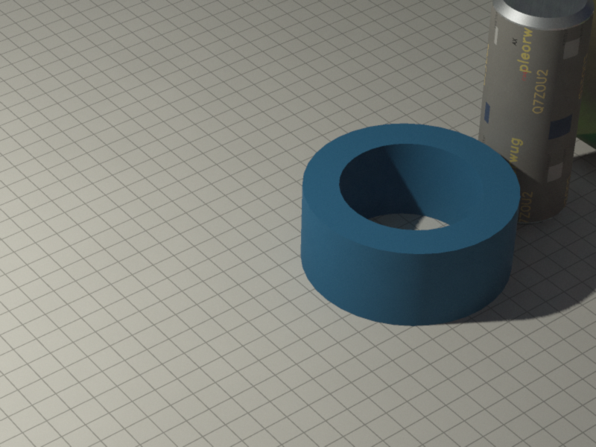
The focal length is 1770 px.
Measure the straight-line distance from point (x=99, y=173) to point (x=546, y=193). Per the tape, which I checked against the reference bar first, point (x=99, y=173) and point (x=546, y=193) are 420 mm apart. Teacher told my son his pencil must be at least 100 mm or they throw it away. 420 mm.
